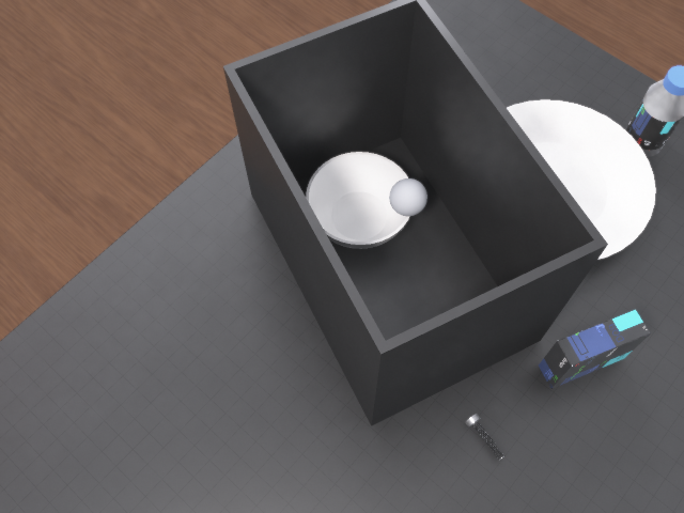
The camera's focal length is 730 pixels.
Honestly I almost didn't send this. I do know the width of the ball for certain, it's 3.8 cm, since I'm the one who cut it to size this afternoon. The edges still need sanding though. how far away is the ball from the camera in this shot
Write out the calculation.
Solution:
Actual span ≈ 3.8 cm (your figure)
Endpoints: (389, 197), (426, 197)
Span in pixels = 426 - 389 = 37 px
Distance = focal length · actual span / span in pixels = 730 · 3.8 / 37 = 75.0 cm
